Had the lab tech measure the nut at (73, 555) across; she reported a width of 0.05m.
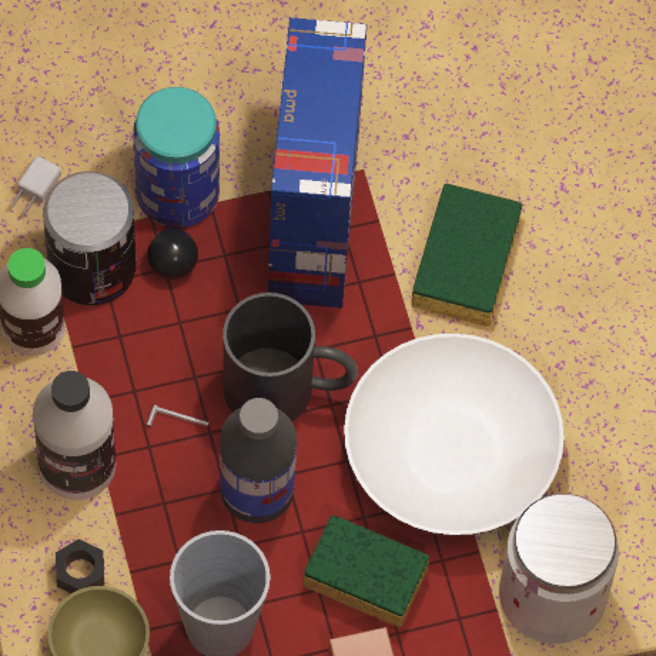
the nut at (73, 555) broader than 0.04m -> Yes.
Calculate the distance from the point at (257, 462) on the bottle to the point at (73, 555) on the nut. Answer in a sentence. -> A string stretched from the point at (257, 462) on the bottle to the point at (73, 555) on the nut would measure 0.24m.
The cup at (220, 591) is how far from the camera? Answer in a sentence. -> The depth of the cup at (220, 591) is 3.81m.
